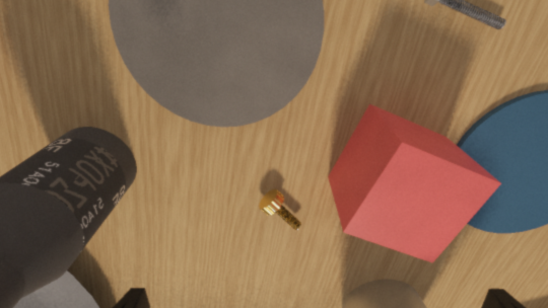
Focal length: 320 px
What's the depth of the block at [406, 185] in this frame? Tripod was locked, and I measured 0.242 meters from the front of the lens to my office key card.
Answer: The distance from the camera to the block at [406, 185] is 0.129 meters.
